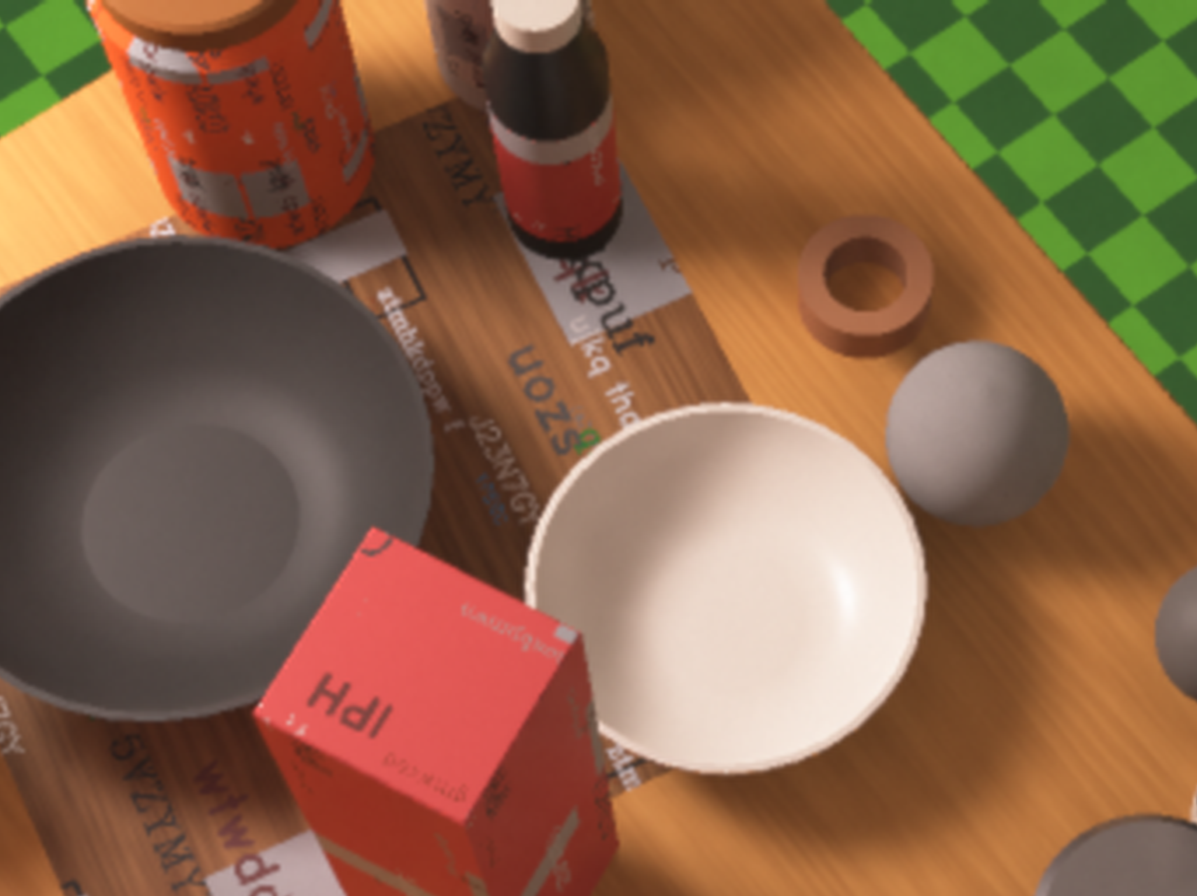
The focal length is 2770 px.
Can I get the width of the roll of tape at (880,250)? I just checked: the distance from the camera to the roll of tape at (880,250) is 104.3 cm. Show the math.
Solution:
Distance = 104.3 cm (as stated)
Edges: (799, 287), (929, 287)
Size in pixels = 929 - 799 = 130 px
True size = distance × size in pixels / focal length = 104.3 × 130 / 2770 = 4.9 cm
